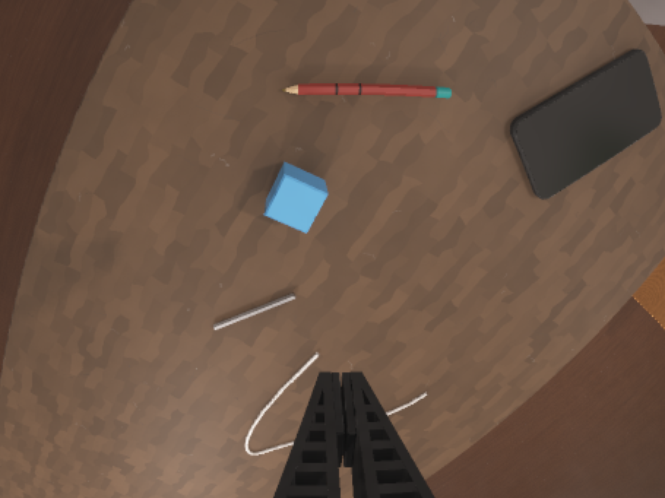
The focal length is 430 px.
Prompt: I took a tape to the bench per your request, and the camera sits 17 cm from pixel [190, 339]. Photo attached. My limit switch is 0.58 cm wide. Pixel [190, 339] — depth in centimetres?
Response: 17 cm.

